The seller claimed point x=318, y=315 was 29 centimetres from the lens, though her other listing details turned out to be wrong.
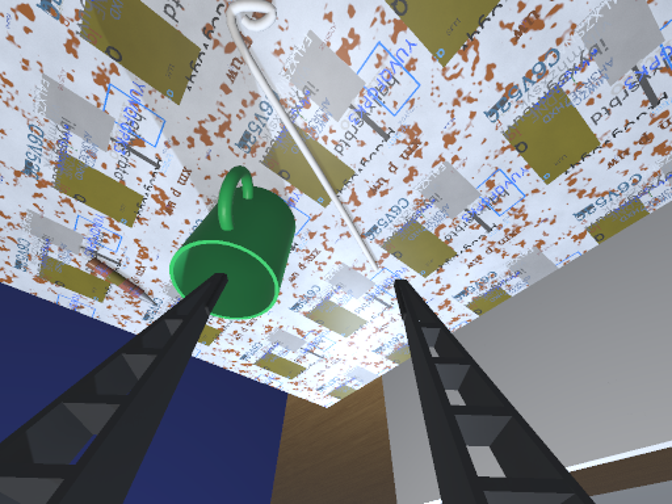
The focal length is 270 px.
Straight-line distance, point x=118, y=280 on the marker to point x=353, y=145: 32.9 centimetres.
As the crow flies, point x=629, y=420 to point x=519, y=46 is 45.7 centimetres.
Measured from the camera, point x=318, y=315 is 38.8 centimetres away.
